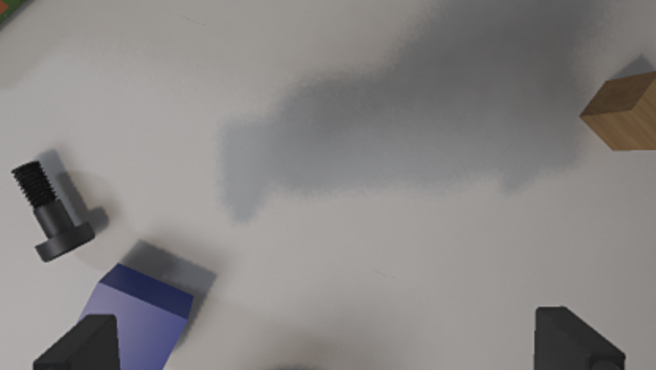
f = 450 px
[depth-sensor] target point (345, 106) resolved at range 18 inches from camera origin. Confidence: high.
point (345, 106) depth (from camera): 18 inches
